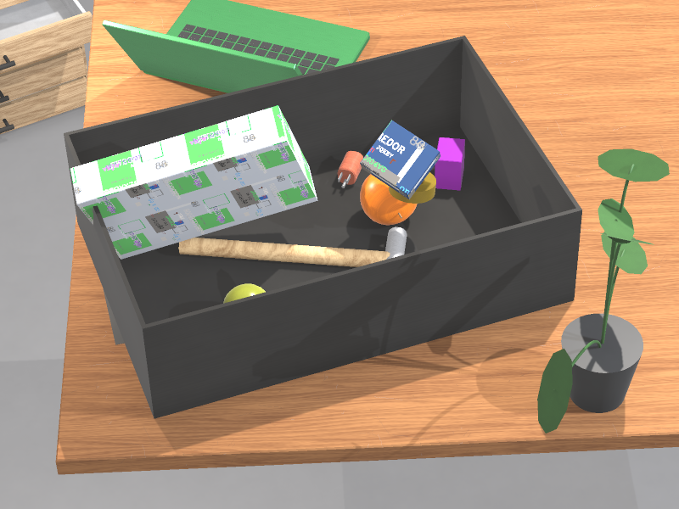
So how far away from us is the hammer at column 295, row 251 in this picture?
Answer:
2.7 meters
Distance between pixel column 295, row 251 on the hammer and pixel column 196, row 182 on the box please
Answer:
0.21 meters
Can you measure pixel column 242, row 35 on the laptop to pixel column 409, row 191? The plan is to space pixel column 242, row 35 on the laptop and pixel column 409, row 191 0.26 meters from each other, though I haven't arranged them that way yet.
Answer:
0.57 meters
